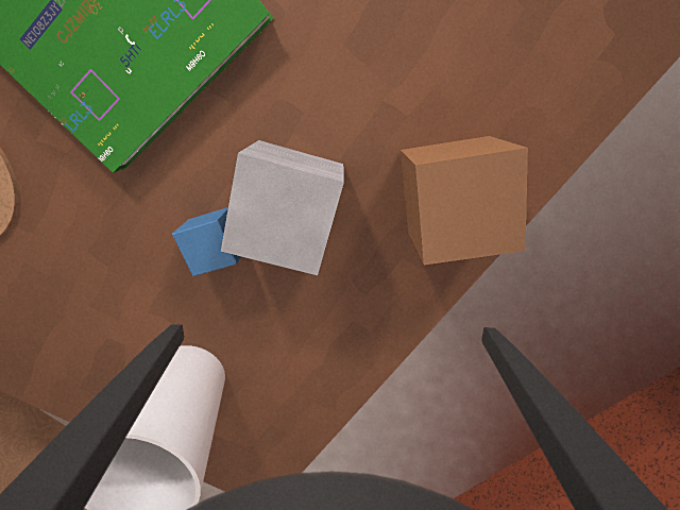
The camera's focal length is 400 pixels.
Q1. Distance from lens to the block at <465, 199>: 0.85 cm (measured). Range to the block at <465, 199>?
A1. It looks closer to 22 cm, so I'd double-check that 0.85 cm.

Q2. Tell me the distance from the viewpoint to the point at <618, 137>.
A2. ~27 cm

